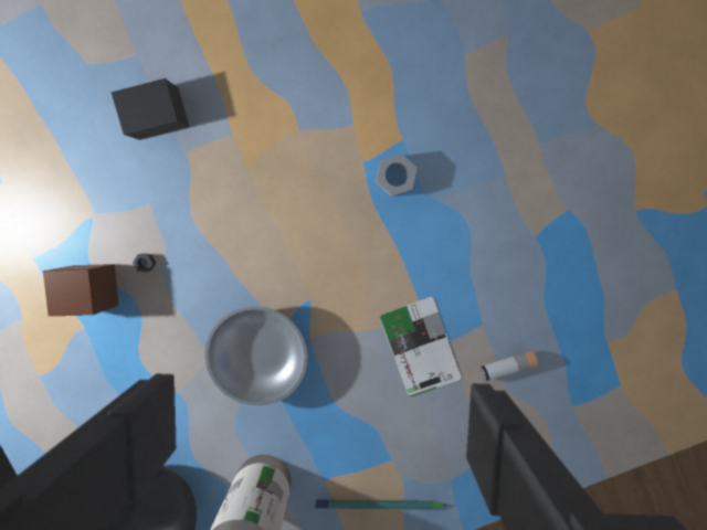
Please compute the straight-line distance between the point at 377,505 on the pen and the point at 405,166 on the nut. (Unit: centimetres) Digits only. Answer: 32.6
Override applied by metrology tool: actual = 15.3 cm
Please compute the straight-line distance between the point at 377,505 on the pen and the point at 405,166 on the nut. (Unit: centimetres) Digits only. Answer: 15.3
